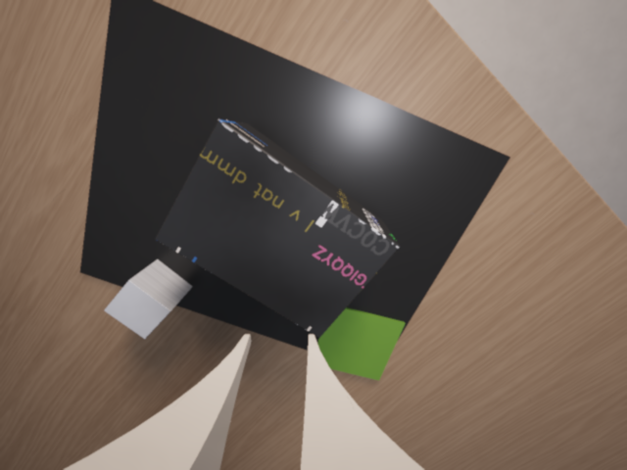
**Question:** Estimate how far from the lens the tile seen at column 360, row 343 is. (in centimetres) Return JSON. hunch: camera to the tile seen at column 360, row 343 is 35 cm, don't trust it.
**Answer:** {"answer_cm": 30.5}

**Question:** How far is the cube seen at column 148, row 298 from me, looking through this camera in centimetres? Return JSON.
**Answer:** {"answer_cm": 24.7}

